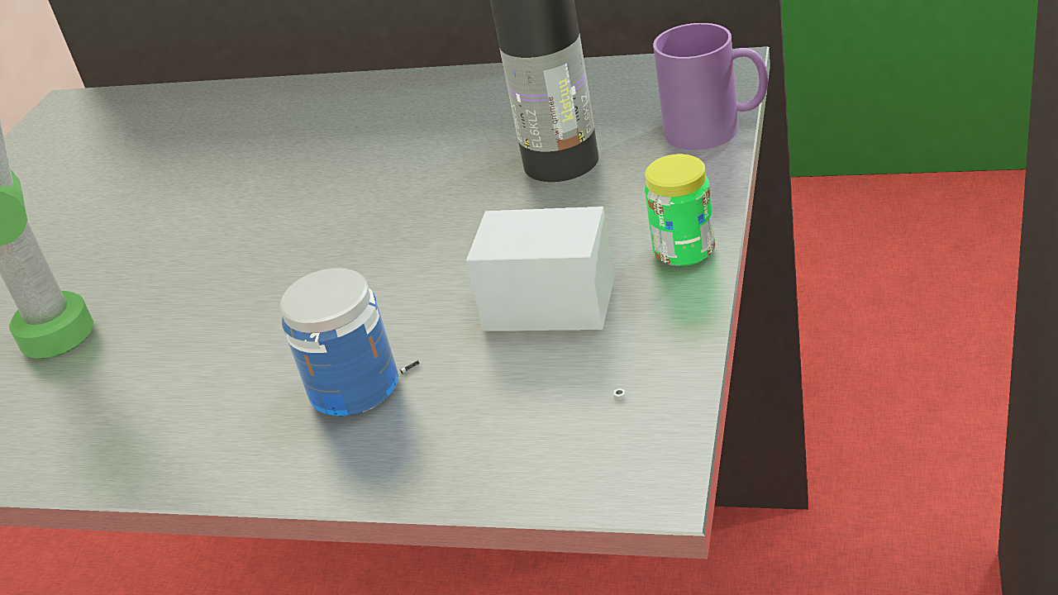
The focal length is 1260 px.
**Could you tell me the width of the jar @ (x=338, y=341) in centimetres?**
8.4 cm

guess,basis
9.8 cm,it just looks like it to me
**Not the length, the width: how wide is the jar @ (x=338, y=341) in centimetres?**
8.4 cm

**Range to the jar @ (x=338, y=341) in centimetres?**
109.6 cm

